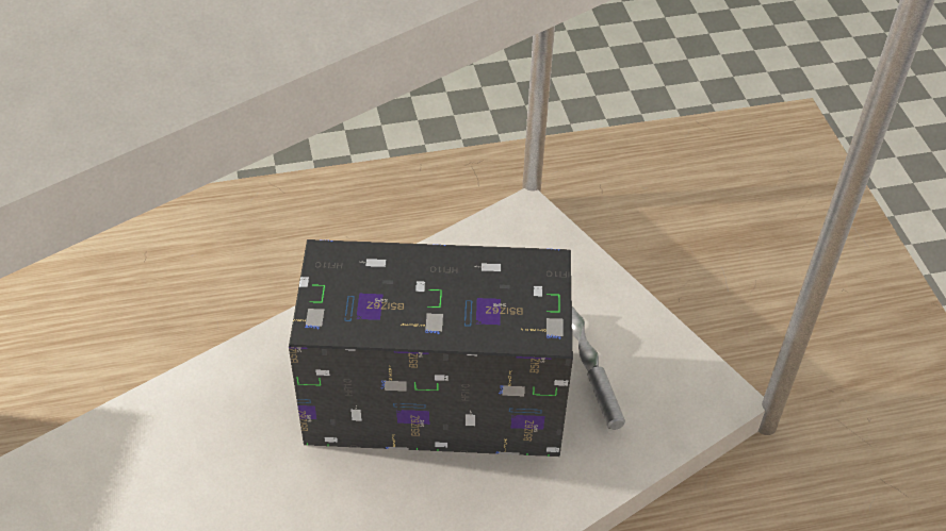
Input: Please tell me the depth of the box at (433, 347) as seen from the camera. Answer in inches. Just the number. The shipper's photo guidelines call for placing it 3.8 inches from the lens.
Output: 20.3
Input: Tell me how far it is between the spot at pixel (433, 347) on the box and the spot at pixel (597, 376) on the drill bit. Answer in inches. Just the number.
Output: 4.3
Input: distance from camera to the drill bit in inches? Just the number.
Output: 23.2
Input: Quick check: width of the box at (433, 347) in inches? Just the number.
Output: 4.7
